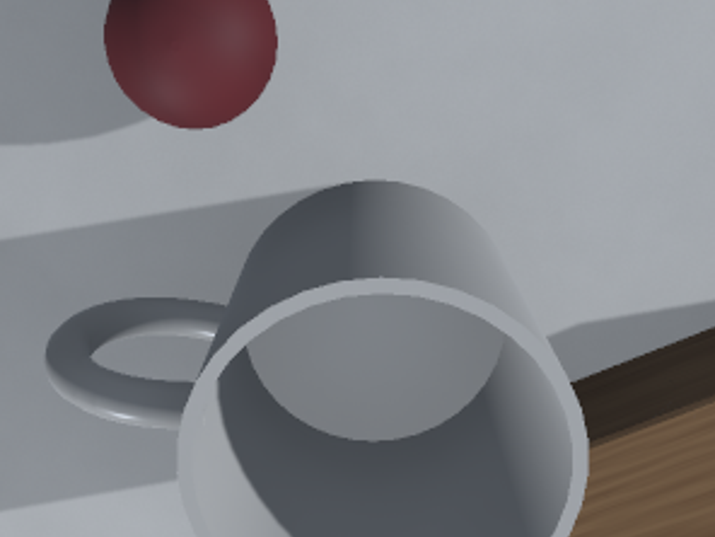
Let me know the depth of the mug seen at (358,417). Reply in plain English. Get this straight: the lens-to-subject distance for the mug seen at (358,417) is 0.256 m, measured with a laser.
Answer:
In camera coordinates, the mug seen at (358,417) has a depth of 0.256 m.
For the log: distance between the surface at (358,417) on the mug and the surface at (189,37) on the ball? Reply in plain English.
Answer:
In the real scene, the surface at (358,417) on the mug and the surface at (189,37) on the ball are separated by 0.118 m, point to point.
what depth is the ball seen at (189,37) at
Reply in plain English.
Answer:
Along the camera's viewing axis, the ball seen at (189,37) is 0.191 m out.
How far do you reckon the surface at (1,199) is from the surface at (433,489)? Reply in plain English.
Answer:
The distance from the surface at (1,199) to the surface at (433,489) is 0.141 m.
